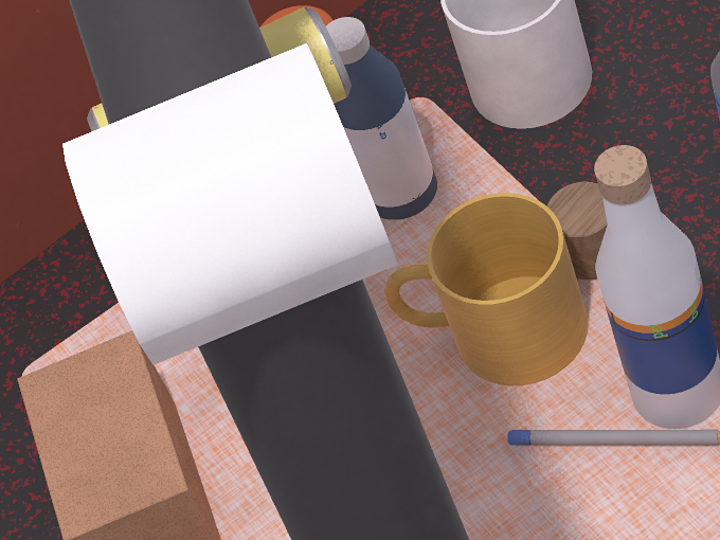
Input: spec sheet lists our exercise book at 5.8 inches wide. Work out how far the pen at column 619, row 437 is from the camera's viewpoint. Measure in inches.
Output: 60.9
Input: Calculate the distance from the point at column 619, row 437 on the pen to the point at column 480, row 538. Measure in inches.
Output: 4.3
